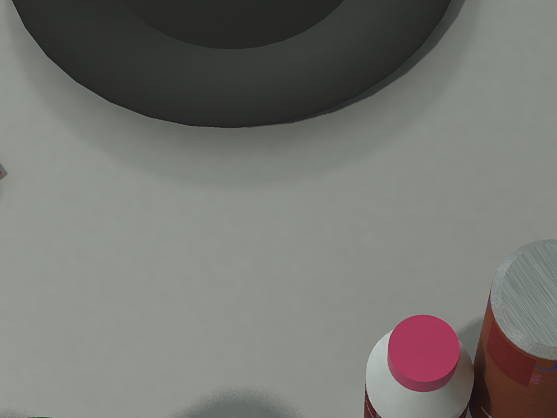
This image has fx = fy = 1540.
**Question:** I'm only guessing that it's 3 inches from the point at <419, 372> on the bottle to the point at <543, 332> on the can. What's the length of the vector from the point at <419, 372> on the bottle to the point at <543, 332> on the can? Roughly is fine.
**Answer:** about 2 inches

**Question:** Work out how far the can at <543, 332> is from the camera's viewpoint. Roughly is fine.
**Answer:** about 24 inches

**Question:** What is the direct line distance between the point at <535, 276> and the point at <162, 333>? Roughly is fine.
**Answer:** about 9 inches

